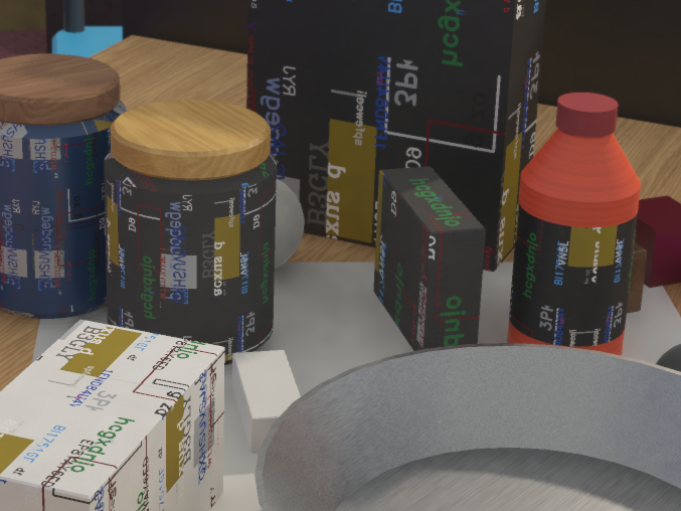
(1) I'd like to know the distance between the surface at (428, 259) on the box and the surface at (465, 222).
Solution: 27 mm
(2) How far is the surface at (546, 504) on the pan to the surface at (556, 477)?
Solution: 24 mm
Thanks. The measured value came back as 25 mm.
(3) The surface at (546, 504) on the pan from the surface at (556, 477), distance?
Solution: 25 mm
